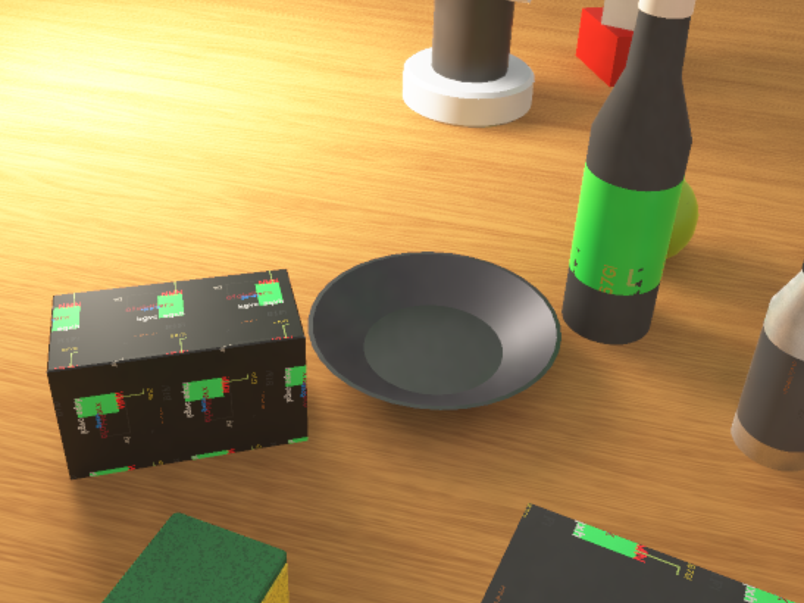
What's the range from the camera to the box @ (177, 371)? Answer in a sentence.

It's about 46.4 cm away.

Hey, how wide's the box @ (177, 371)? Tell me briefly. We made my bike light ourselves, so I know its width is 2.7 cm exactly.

Maybe 12.3 cm.

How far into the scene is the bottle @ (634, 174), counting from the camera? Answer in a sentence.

I'd say 53.8 cm.

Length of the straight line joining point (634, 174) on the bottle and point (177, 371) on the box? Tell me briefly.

Just about 27.4 cm.

